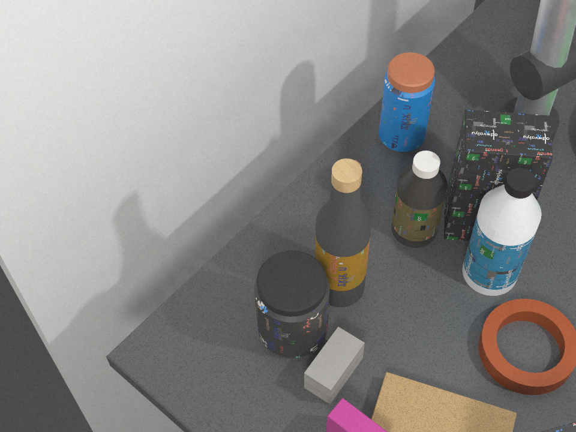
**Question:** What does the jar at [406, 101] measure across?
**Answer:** 6 cm.

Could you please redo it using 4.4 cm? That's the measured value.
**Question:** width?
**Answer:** 4.4 cm.

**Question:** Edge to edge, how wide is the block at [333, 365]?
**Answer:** 3.1 cm.

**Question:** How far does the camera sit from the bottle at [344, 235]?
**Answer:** 68.5 cm.

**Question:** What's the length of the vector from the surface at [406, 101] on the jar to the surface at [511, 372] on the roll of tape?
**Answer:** 25.3 cm.

